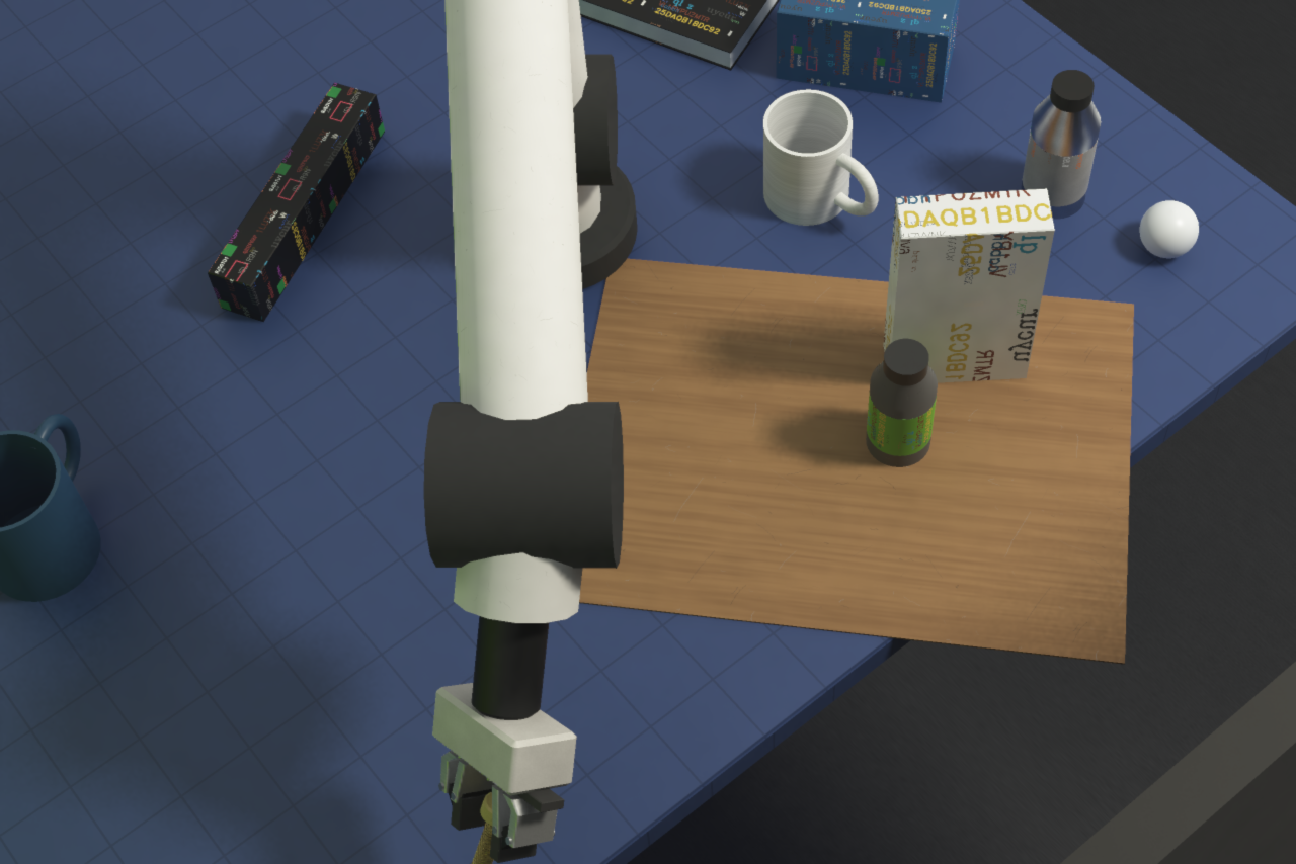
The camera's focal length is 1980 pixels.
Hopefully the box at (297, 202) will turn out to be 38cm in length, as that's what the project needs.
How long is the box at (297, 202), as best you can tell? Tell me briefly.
Estimated 21cm.

